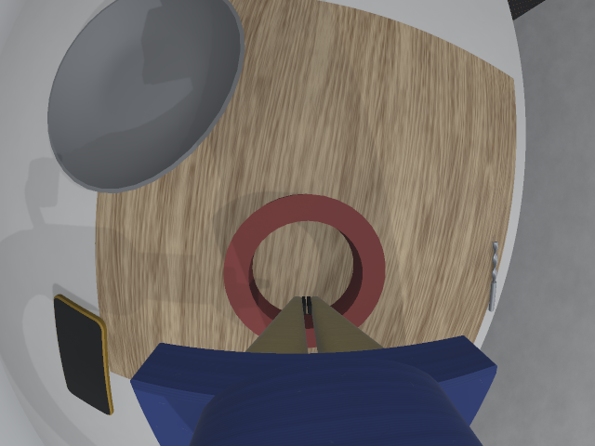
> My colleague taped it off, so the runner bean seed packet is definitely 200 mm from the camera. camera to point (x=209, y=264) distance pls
186 mm
